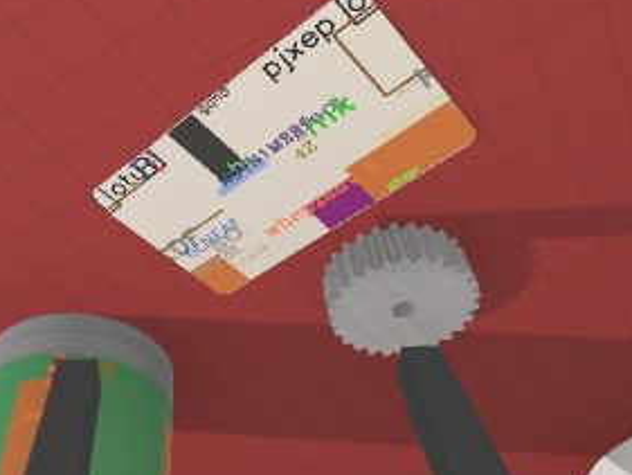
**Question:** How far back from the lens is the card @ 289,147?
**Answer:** 6.4 in

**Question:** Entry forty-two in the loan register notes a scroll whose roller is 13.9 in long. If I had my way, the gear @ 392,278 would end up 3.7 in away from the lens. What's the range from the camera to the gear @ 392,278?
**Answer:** 7.2 in

